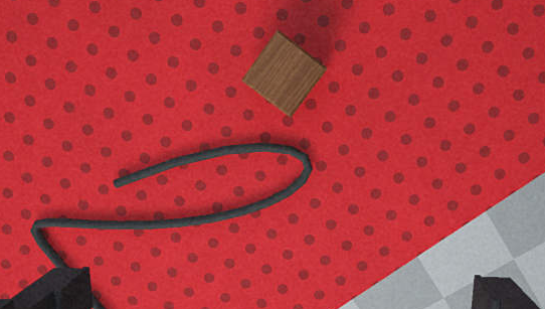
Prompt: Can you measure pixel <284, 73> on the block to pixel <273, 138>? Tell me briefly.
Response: About 0.05 metres.

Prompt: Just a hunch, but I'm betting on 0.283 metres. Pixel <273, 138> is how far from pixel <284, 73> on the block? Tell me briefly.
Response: 0.05 metres

